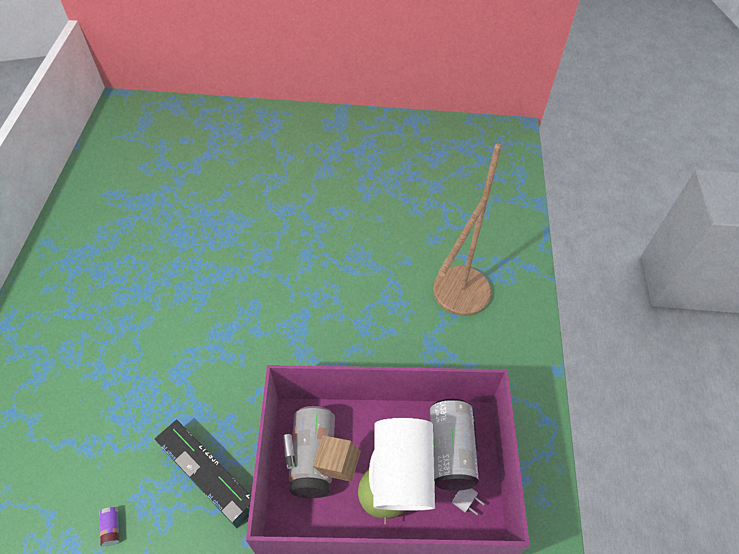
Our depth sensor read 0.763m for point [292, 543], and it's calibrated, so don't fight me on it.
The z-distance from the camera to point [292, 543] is 0.763m.
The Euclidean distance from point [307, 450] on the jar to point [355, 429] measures 0.104m.
